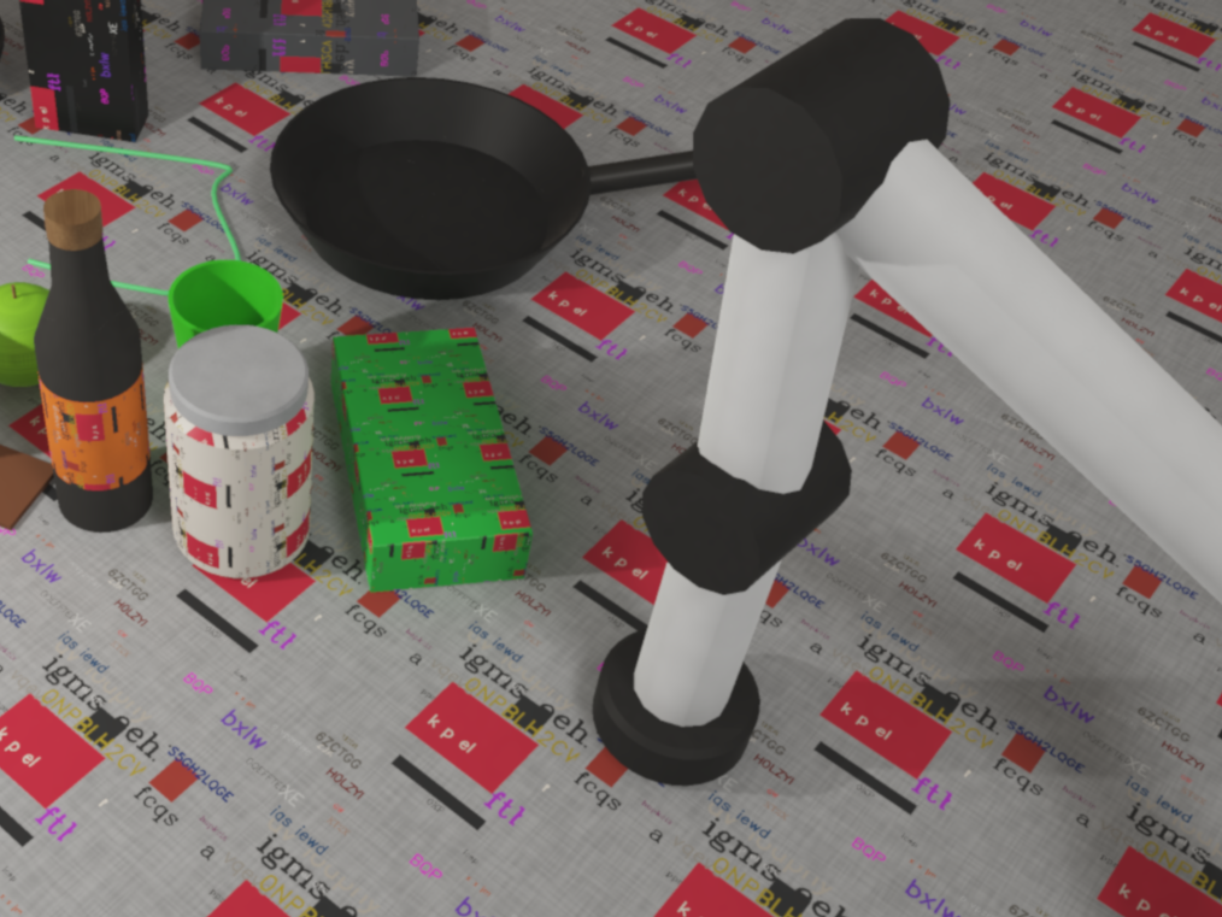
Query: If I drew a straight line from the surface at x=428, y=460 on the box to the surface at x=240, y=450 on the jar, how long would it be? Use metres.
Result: 0.149 m
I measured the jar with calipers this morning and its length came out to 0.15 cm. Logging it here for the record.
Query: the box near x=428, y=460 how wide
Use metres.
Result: 0.103 m
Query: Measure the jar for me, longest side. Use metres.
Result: It looks closer to 0.153 m, so I'd double-check that 0.15 cm.
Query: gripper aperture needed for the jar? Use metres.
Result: 0.081 m
